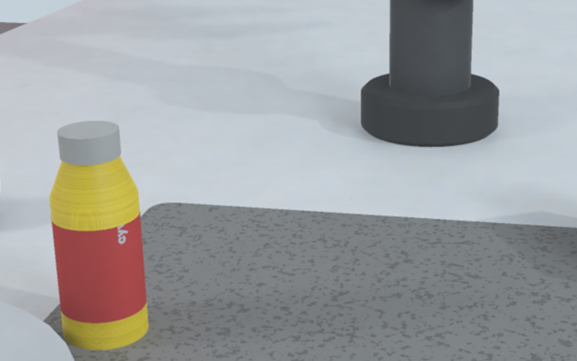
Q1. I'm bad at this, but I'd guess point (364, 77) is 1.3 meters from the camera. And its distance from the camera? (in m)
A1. Depth: 1.037 meters.

